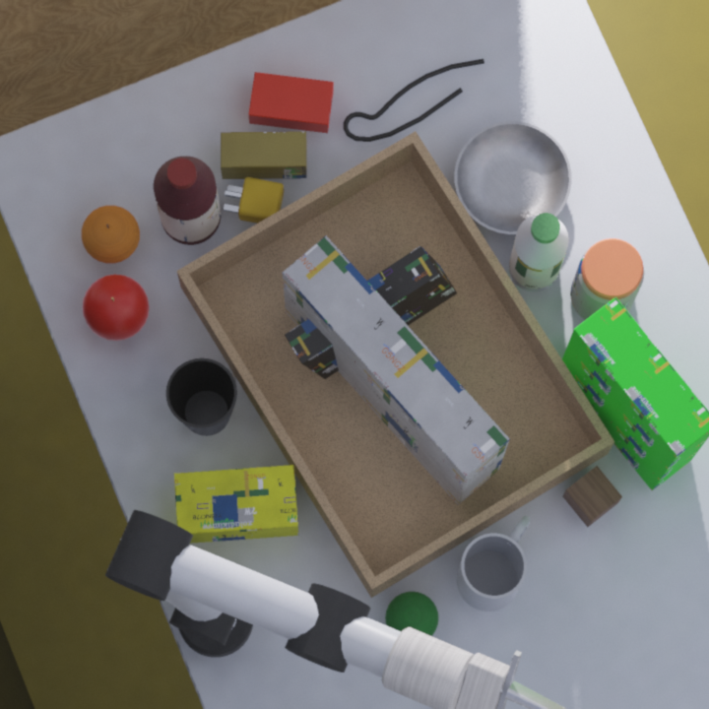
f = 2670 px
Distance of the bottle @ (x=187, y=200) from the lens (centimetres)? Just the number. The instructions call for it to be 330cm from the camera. 280
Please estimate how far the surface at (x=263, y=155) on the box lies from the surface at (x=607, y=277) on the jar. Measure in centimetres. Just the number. 40
